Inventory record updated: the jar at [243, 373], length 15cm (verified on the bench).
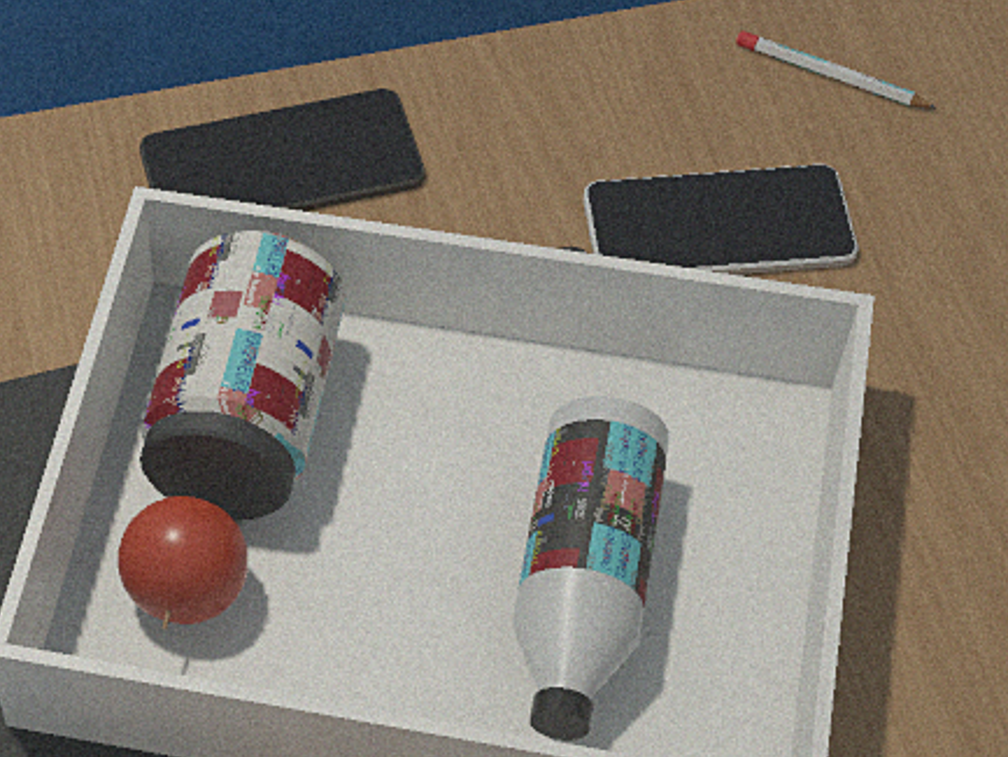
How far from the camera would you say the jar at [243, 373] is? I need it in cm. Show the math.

Actual size ≈ 15.0 cm, as given
Edge pixels: (208, 499), (282, 237)
Apparent size = √((282 − 208)² + (499 − 237)²) = 272 px
Focal length ≈ 2240 px
Depth = focal length × actual size / apparent size = 2240 × 15.0 / 272 = 123.5 cm
